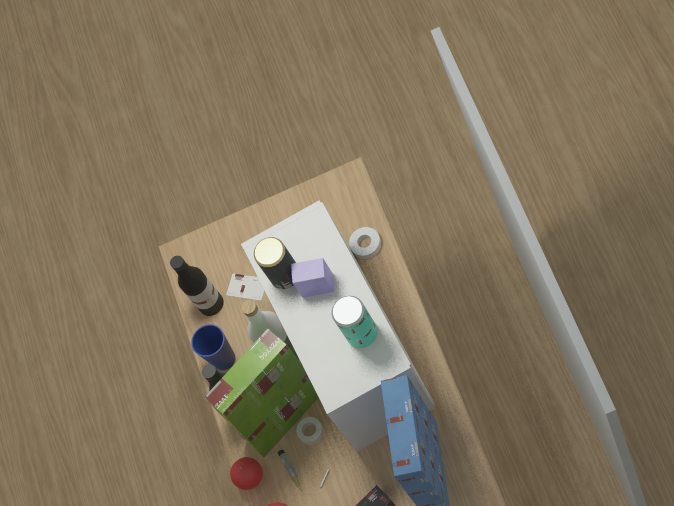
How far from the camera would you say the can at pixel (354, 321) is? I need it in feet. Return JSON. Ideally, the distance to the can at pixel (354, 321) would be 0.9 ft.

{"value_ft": 10.7}

